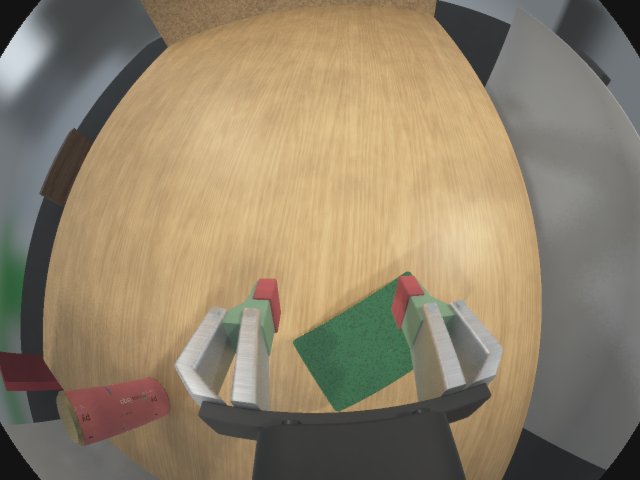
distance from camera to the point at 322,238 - 0.221 m.
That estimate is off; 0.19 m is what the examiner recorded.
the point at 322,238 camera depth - 0.19 m.
